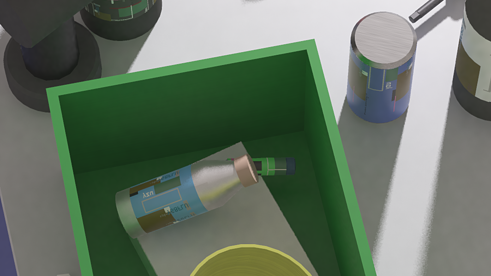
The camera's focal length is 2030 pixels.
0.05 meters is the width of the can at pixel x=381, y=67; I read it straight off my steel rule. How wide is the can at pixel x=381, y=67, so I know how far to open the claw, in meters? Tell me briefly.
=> From what you told me, 0.05 meters.
